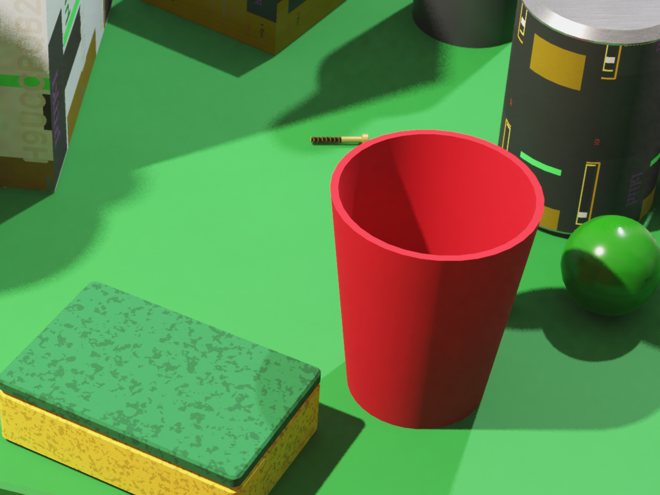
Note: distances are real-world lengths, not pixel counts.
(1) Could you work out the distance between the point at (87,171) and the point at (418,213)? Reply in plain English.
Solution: The 3D distance between the point at (87,171) and the point at (418,213) comes to 185 mm.
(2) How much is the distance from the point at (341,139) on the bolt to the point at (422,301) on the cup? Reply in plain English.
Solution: The vector from the point at (341,139) on the bolt to the point at (422,301) on the cup has a length of 211 mm.
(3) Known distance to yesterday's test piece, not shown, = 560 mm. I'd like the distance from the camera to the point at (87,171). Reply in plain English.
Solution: Seen from the camera, the point at (87,171) lies at a depth of 865 mm.
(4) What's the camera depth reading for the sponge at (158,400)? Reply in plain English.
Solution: The distance between the lens and the sponge at (158,400) is 705 mm.
